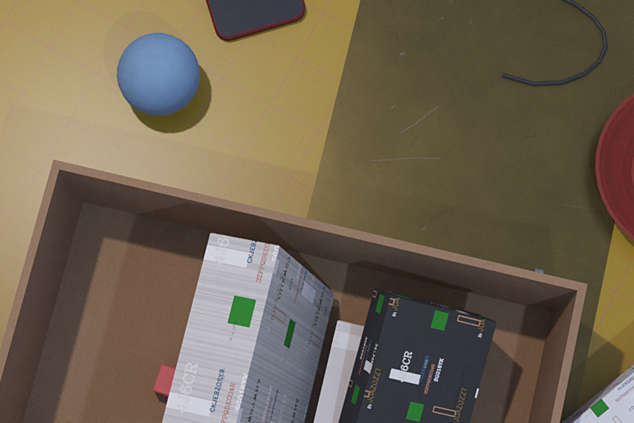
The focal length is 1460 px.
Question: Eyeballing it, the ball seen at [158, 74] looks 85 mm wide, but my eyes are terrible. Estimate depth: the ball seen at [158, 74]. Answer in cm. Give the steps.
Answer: True size ≈ 6.5 cm
Edges: (117, 74), (199, 74)
Size in pixels = 199 − 117 = 82 px
Distance = focal length × true size ÷ size in pixels = 1460 × 6.5 ÷ 82 = 115.7 cm
